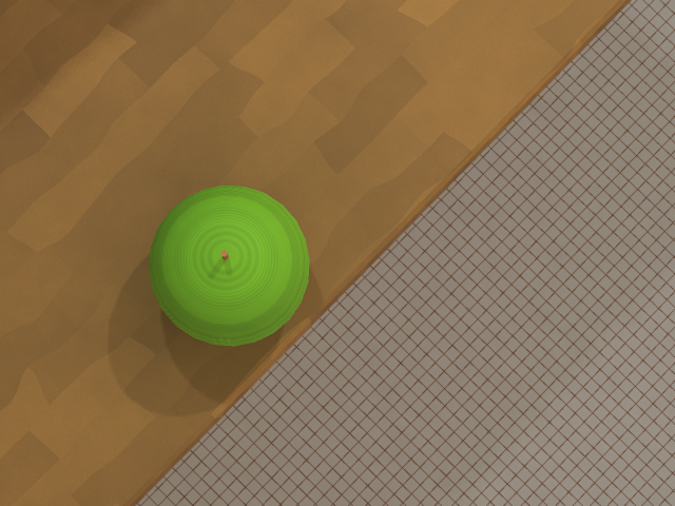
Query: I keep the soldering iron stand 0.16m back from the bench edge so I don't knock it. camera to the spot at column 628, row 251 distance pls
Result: roughly 1.72m
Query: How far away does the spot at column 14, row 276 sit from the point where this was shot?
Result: roughly 0.8m
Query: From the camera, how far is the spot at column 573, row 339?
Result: roughly 1.71m
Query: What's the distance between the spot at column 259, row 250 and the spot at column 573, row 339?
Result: roughly 1m
